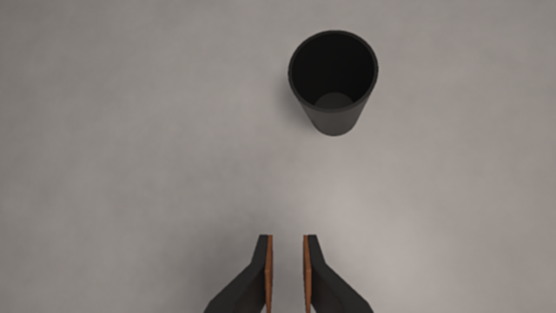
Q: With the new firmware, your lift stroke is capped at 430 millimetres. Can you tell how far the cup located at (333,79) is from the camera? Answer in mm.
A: 370 mm
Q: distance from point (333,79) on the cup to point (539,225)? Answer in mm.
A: 229 mm
